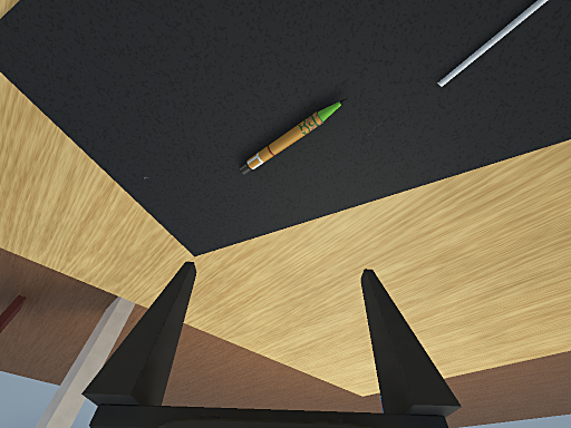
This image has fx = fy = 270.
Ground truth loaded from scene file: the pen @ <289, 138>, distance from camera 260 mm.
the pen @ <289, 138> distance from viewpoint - 260 mm
